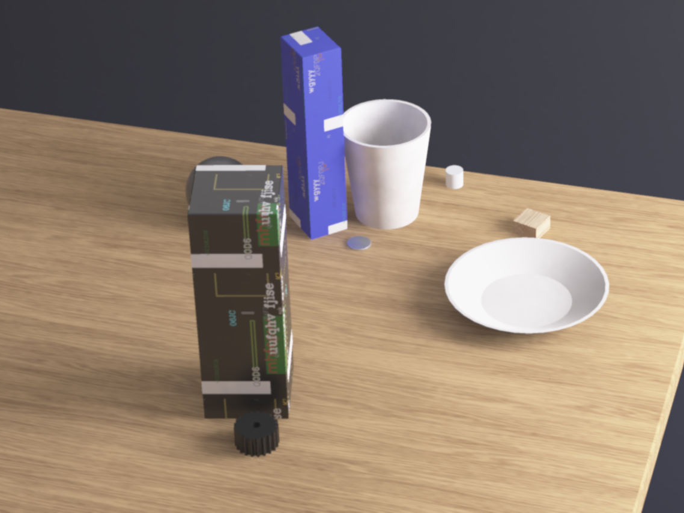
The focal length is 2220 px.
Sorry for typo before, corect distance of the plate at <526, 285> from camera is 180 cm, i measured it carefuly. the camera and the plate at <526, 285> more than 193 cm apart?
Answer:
No.
